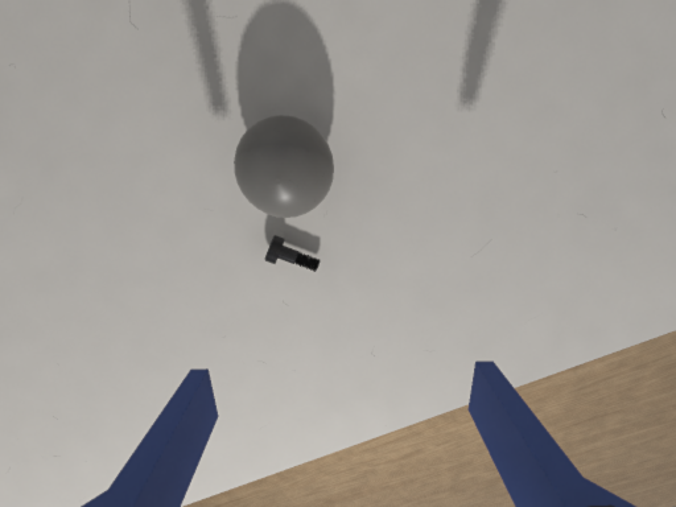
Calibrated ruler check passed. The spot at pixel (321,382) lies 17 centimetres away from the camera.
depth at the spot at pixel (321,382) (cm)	17
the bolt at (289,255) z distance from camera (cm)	12.4
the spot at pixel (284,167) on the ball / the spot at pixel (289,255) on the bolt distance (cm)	4.6
